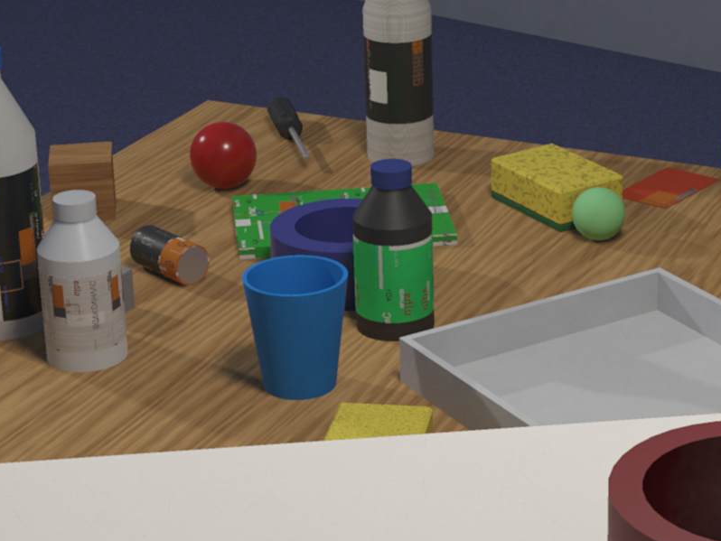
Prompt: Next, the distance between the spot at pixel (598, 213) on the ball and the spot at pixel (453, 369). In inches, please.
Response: 12.6 inches

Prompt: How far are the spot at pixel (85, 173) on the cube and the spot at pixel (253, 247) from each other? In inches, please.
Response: 6.8 inches

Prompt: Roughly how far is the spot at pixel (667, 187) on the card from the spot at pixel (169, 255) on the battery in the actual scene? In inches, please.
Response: 17.8 inches

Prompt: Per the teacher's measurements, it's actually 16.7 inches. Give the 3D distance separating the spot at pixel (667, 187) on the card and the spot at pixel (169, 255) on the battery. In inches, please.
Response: 16.7 inches

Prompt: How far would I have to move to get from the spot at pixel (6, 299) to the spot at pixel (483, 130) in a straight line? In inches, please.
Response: 113 inches

